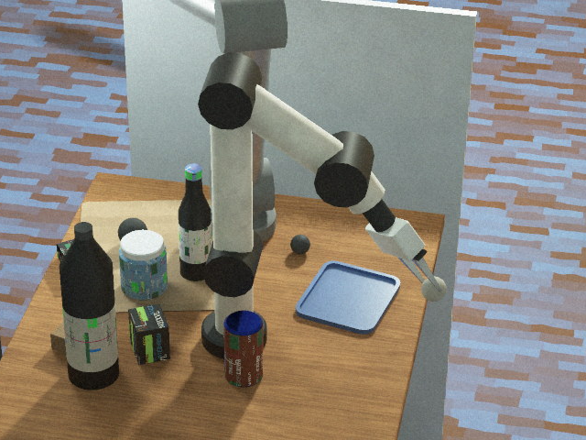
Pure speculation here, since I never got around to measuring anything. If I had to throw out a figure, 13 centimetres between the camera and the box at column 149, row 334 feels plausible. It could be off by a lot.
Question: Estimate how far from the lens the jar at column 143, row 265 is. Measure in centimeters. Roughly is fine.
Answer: 314

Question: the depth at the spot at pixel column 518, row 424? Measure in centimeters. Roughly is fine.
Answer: 421

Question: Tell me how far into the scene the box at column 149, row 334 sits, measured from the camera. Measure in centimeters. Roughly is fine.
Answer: 302

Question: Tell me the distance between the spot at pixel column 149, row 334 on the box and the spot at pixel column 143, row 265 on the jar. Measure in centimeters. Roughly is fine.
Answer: 17

